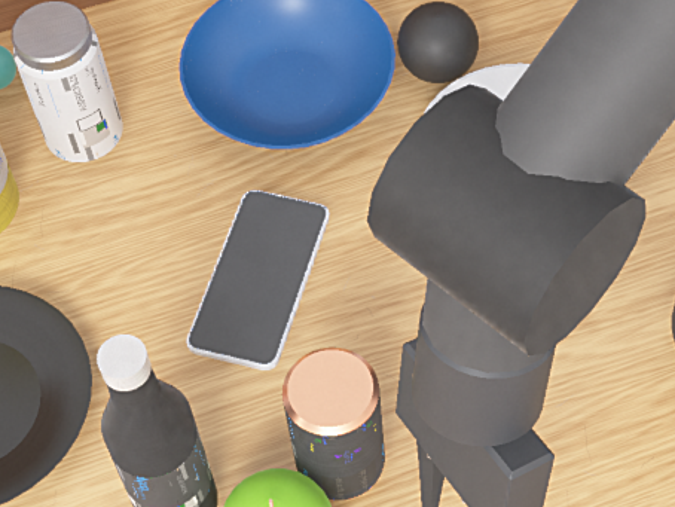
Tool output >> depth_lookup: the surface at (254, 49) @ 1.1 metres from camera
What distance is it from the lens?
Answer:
1.1 metres
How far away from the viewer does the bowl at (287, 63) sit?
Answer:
1.094 metres
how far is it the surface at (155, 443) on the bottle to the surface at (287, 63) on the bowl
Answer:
0.365 metres
